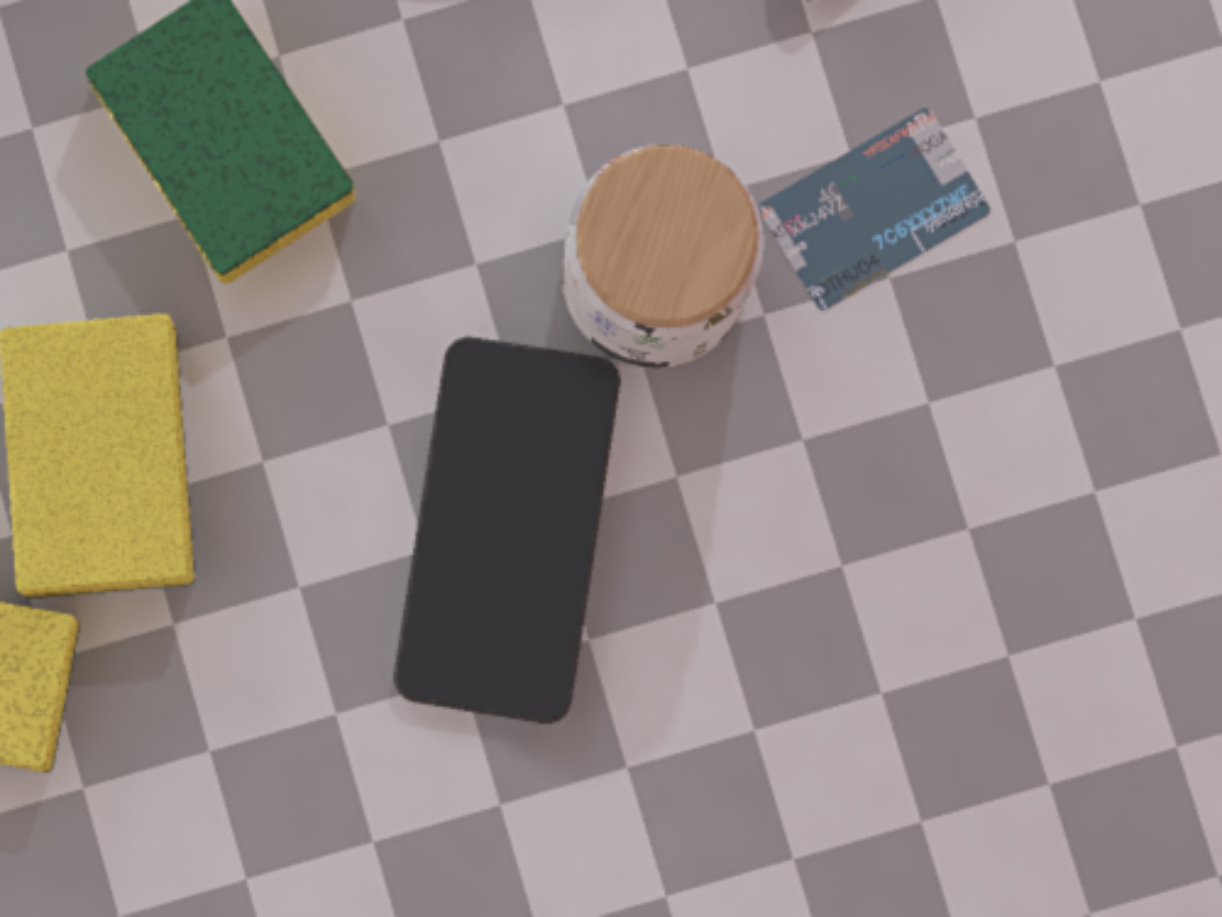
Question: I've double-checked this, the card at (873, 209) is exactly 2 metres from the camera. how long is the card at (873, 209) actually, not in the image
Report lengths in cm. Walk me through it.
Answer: Distance from the camera ≈ 200.0 cm (as stated)
Endpoints: (790, 258), (958, 159)
Size in pixels = √((958 - 790)² + (258 - 159)²) = 195 px
Focal length ≈ 4550 px
Physical size = distance from the camera × size in pixels / focal length = 200.0 × 195 / 4550 = 8.6 cm
